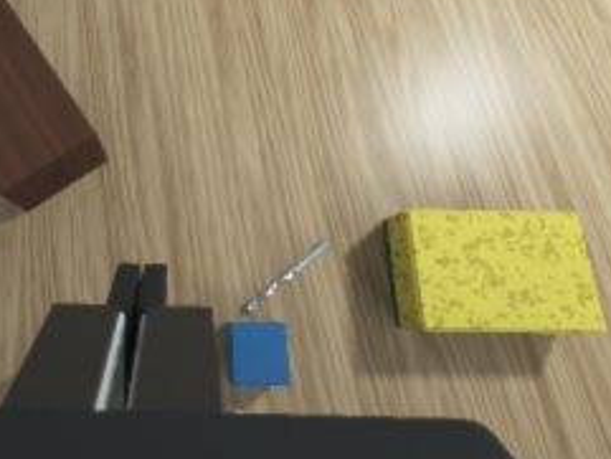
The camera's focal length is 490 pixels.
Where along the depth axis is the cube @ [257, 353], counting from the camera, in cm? 25.1 cm
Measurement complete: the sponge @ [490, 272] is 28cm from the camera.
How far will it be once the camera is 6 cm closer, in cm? 22 cm
